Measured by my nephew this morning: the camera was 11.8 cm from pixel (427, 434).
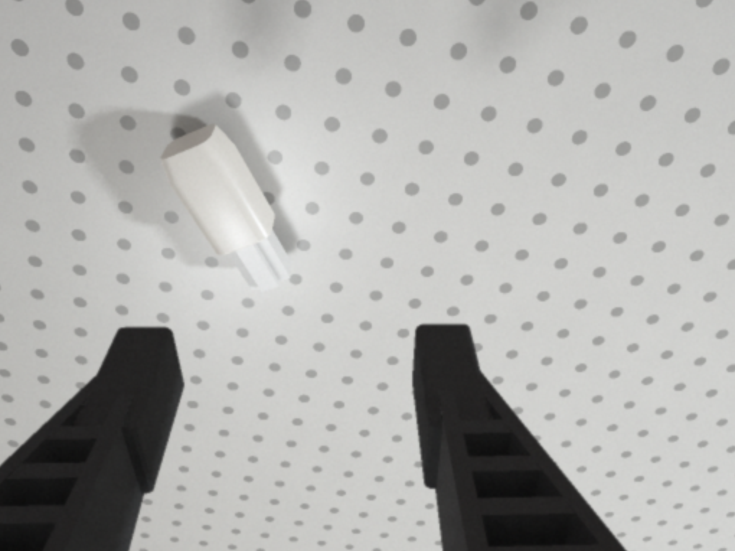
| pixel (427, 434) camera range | 11.8 cm |
